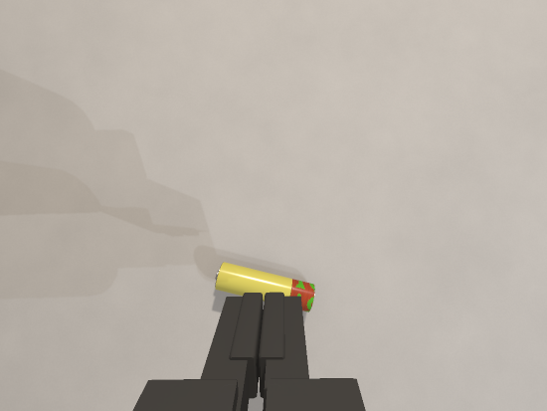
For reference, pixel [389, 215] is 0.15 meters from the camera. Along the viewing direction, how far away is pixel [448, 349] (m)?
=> 0.145
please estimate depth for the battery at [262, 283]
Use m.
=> 0.135
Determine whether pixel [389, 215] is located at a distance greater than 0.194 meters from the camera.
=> No
